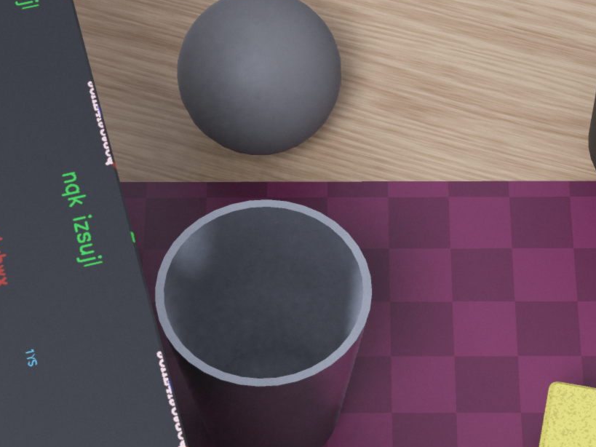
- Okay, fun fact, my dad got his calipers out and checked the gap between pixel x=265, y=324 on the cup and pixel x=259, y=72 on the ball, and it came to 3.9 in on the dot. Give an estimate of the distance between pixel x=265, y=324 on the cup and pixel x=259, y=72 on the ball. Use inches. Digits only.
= 3.9
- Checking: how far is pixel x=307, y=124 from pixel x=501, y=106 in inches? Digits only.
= 3.7
